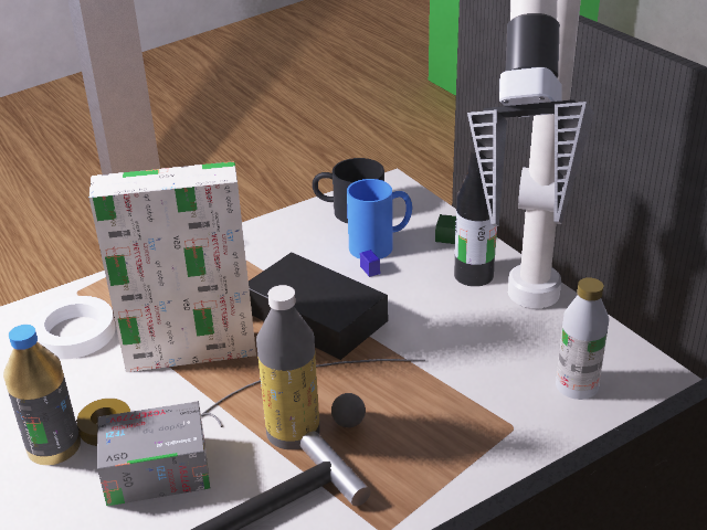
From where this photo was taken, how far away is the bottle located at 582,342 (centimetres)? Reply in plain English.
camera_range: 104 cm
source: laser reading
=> 104 cm.
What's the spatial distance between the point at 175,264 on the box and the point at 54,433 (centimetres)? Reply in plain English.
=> It comes to 21.6 cm.
